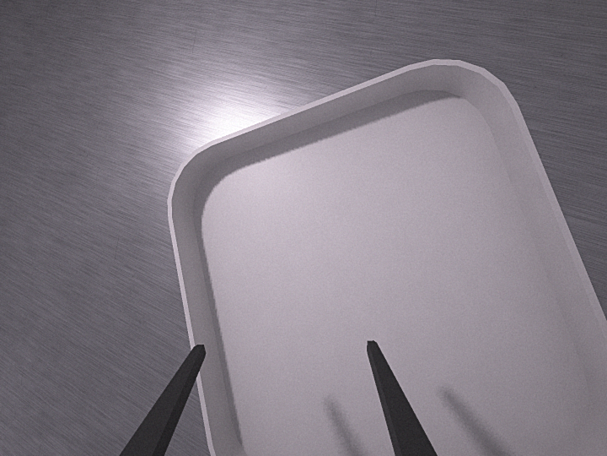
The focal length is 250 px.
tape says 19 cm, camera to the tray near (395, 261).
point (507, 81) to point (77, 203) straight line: 41 cm
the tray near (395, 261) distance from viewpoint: 19 cm
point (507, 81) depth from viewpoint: 19 cm
